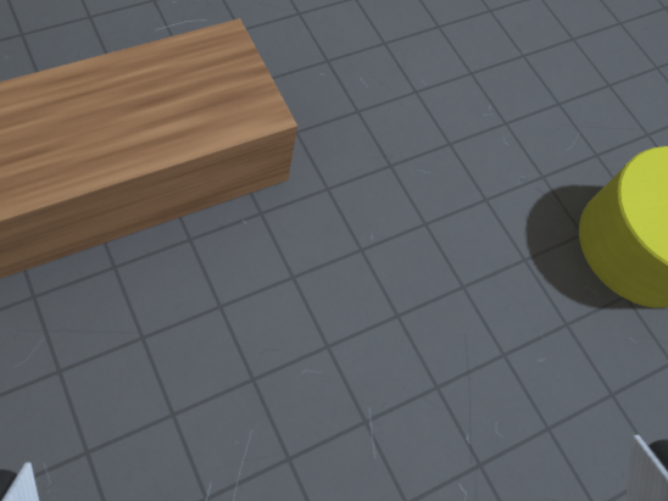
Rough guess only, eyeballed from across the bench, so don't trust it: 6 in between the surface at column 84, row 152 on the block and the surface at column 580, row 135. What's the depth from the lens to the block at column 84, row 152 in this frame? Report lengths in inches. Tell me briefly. Estimated at 5.9 in.
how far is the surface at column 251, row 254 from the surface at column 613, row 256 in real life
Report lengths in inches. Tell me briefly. Approximately 3.6 in.
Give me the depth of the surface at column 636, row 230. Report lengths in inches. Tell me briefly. It's roughly 6.7 in from the lens.
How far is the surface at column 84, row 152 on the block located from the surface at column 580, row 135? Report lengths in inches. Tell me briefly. 5.6 in
